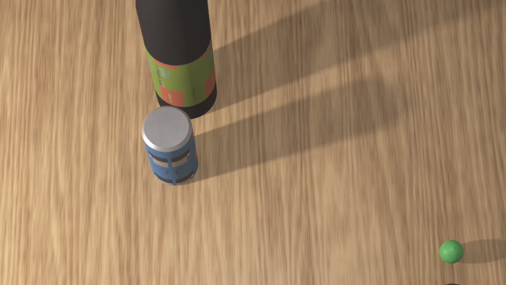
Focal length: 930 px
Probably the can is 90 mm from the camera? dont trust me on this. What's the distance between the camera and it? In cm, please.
118.6 centimetres.

